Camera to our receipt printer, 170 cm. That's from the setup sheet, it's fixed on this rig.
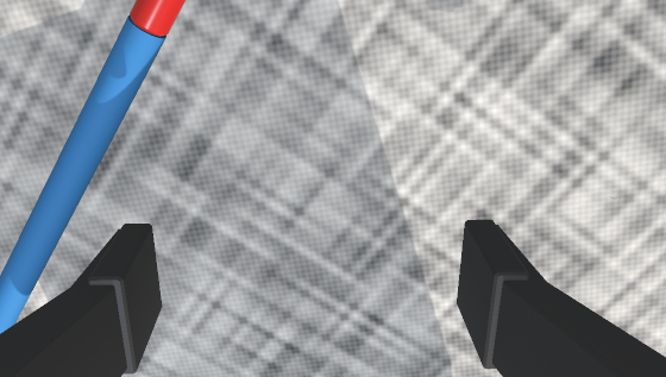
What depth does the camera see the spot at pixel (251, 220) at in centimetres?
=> 16 cm
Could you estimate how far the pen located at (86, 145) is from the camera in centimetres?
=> 14 cm
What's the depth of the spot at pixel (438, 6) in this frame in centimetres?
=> 13.5 cm
